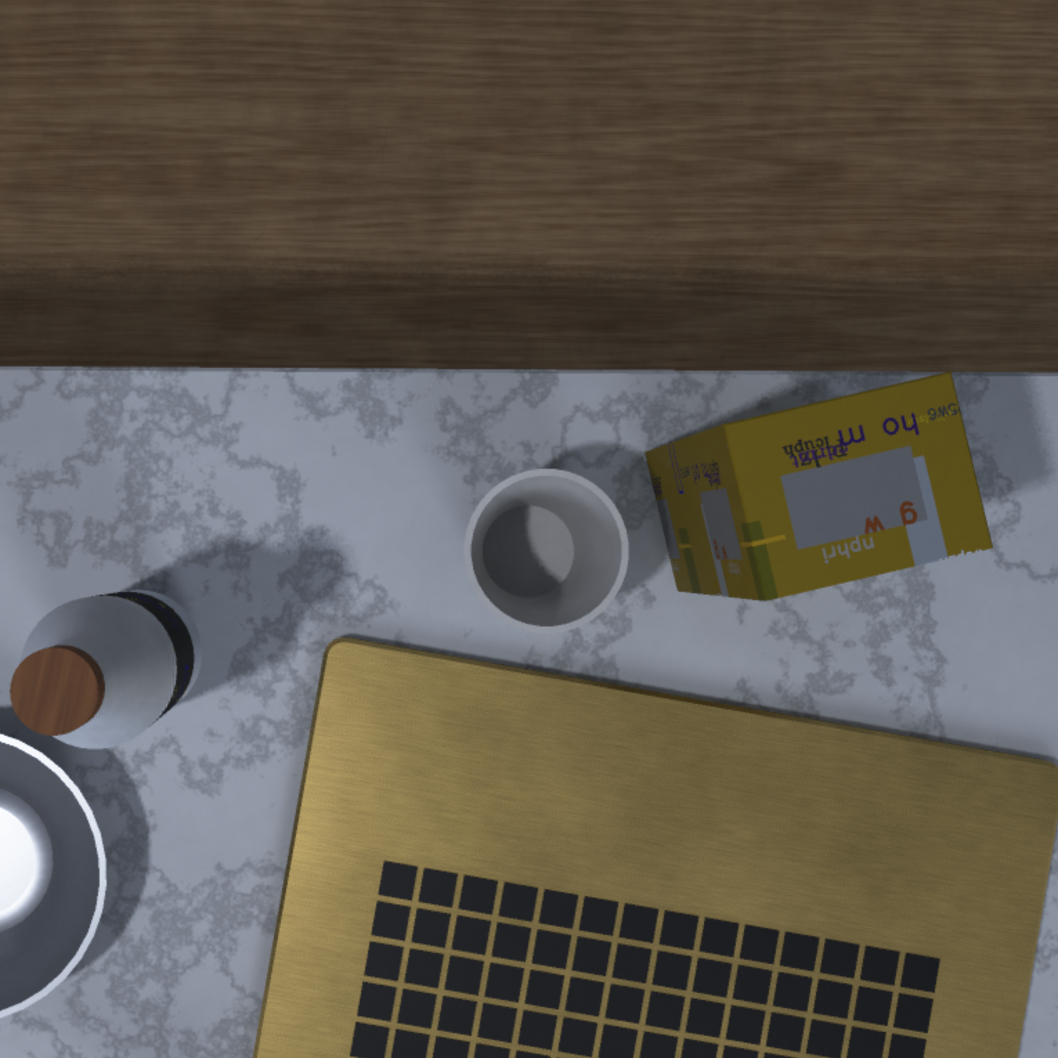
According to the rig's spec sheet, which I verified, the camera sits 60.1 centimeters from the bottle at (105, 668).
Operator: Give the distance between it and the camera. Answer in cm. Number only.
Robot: 60.1
